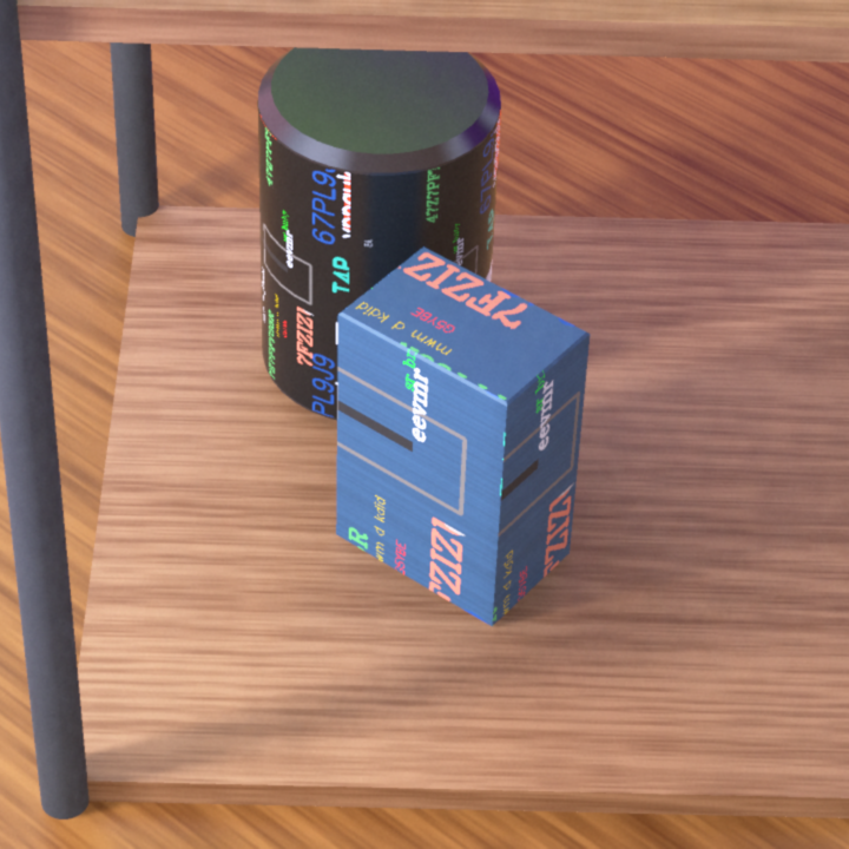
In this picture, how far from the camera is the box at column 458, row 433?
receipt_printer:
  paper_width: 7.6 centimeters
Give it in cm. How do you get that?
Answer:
Real size ≈ 10.0 cm
Opposite edges: (439, 594), (469, 271)
Apparent size = √((469 − 439)² + (594 − 271)²) = 324 px
Focal length ≈ 2690 px
Distance from the camera = focal length × real size ÷ apparent size = 2690 × 10.0 ÷ 324 = 83.0 cm
